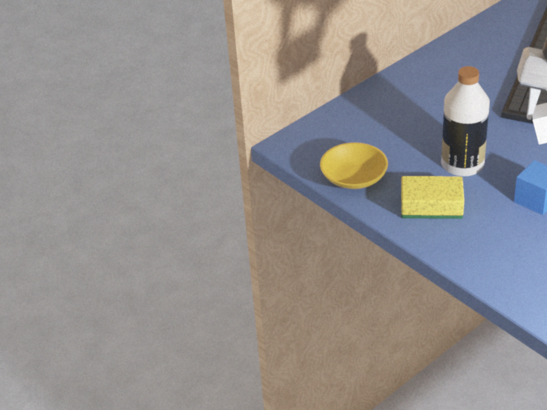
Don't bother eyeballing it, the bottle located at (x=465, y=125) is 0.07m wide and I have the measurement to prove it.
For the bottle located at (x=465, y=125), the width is 0.07m.
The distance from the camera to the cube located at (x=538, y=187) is 1.82m.
